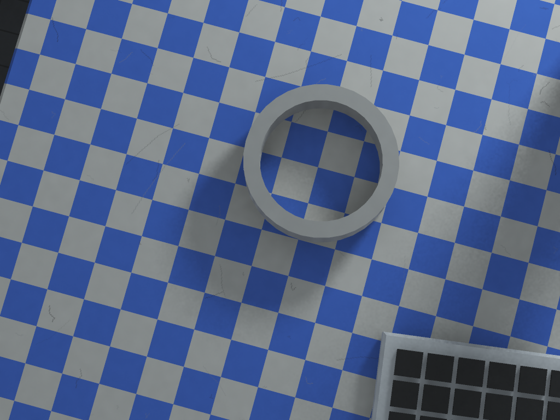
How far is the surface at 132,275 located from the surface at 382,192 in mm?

roughly 165 mm

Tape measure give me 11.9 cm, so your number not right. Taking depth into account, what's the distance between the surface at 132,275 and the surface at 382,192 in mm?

119 mm

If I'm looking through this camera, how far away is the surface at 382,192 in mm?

roughly 605 mm

